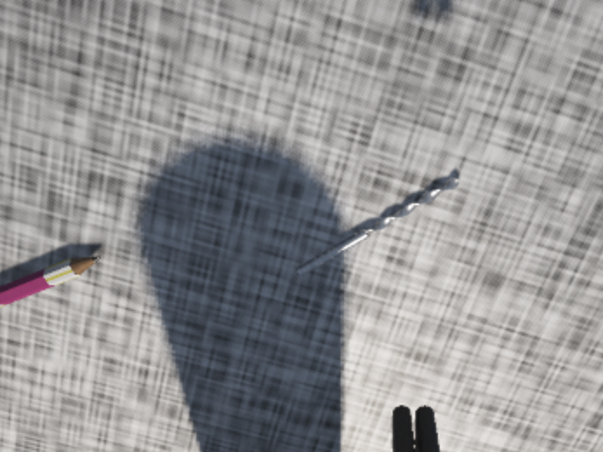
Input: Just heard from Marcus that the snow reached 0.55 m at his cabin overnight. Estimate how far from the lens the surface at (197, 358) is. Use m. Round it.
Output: 0.22 m.
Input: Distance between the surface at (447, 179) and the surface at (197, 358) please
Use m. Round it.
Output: 0.11 m.
